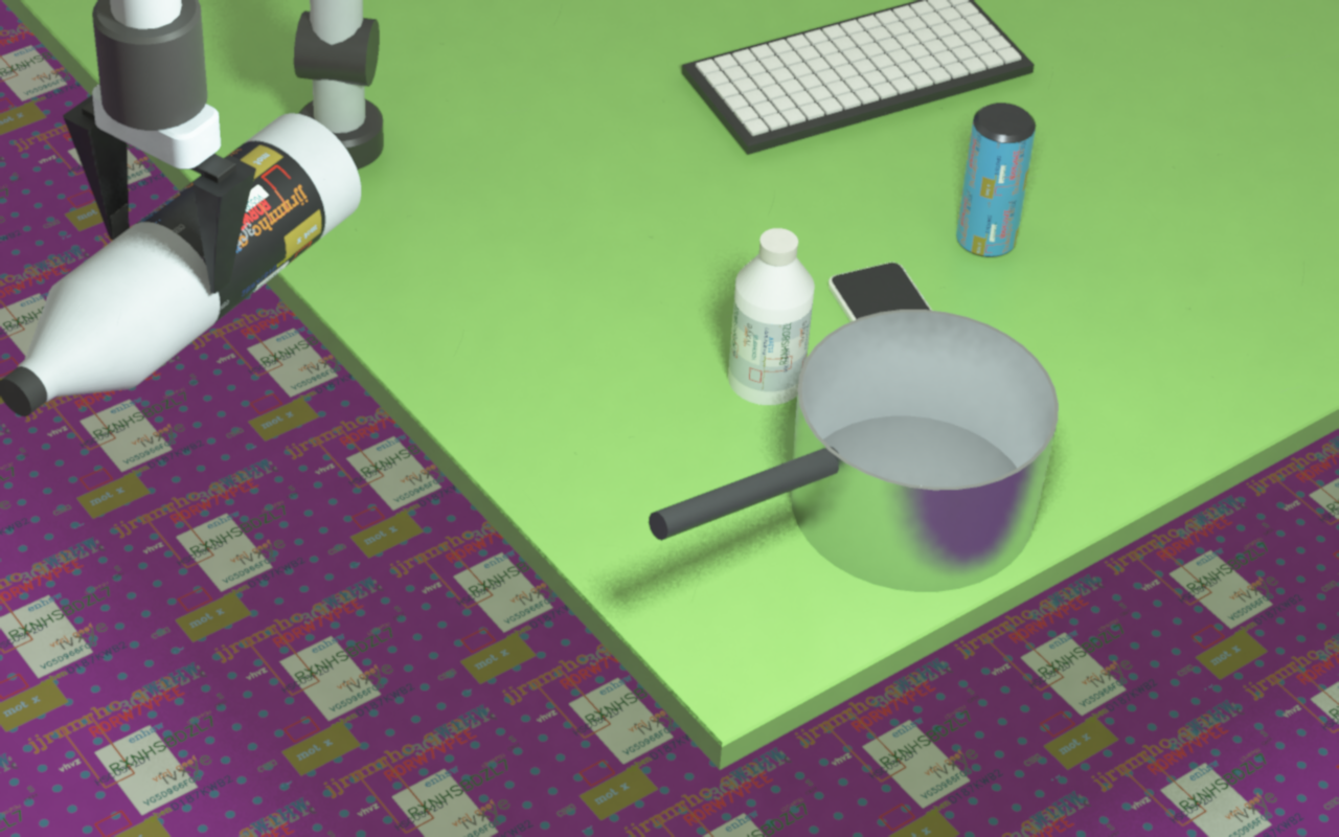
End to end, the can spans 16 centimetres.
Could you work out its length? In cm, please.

Based on your figure, 16 cm.

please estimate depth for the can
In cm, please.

The camera is 289 cm from the can.

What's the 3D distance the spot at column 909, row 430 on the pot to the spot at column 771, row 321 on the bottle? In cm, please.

I get 17 cm.

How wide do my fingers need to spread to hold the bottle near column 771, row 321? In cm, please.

7 cm wide.

